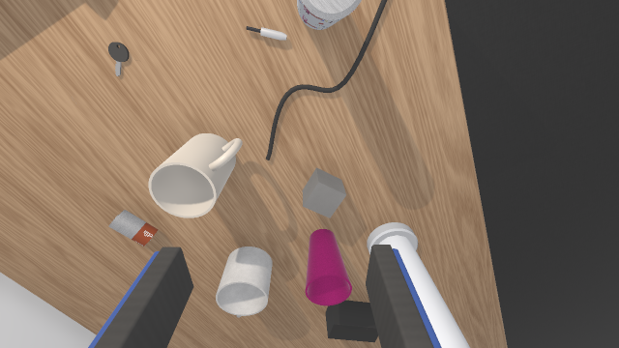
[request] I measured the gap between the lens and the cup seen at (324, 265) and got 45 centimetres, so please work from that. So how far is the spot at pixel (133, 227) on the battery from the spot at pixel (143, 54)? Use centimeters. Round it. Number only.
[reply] 32
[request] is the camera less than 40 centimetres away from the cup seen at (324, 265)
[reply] No
